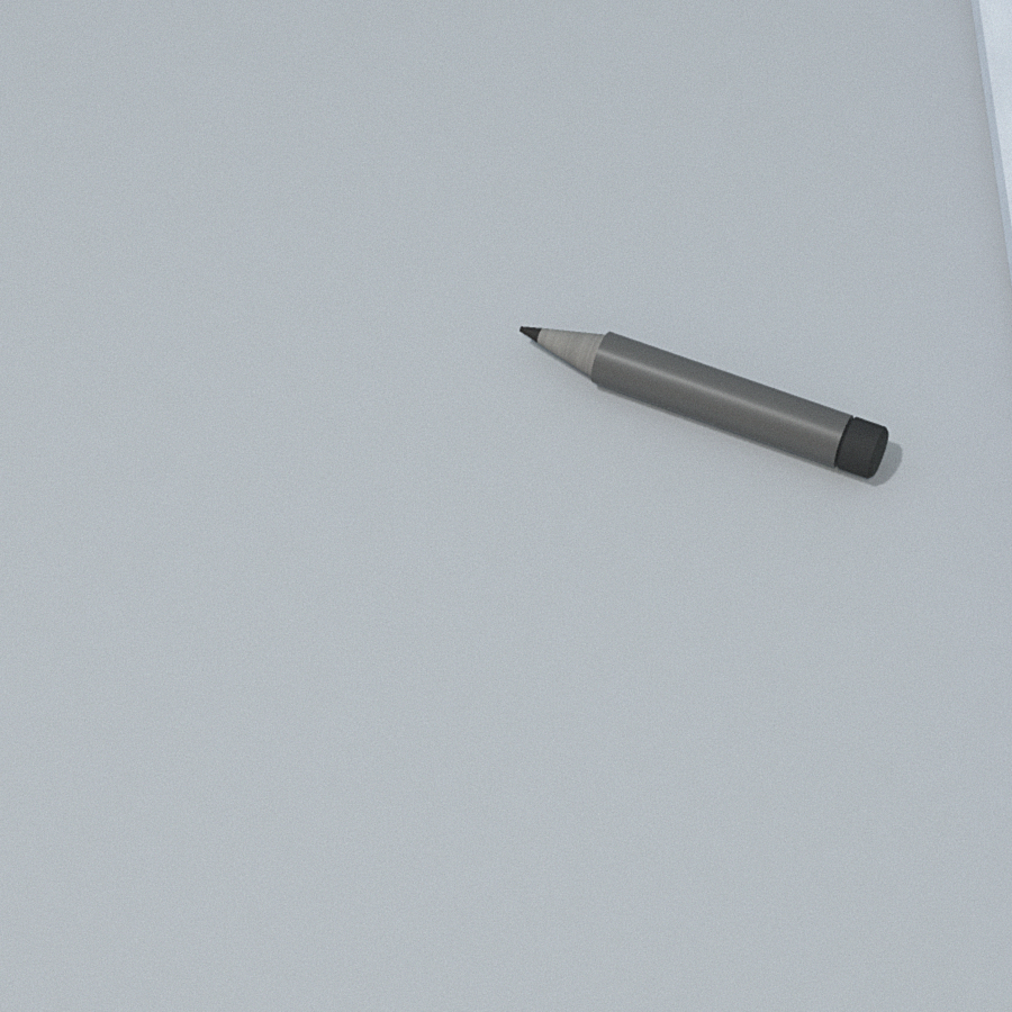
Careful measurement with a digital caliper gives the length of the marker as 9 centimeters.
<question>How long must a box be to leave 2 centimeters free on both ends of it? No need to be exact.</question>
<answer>13 centimeters.</answer>
